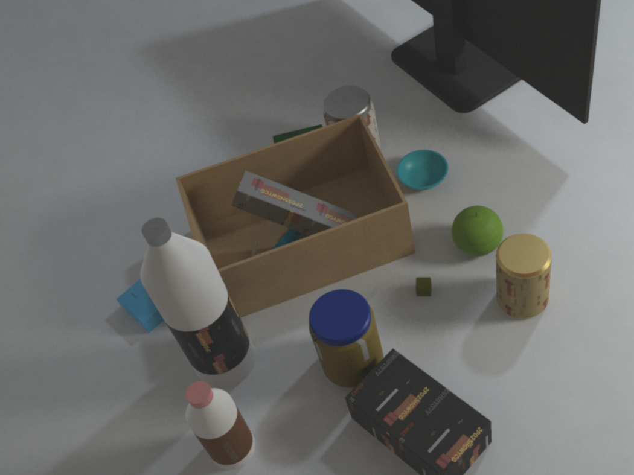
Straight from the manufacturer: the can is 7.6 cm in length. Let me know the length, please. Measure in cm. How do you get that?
Physical span: about 7.6 cm (as stated)
Answer: 7.6 cm
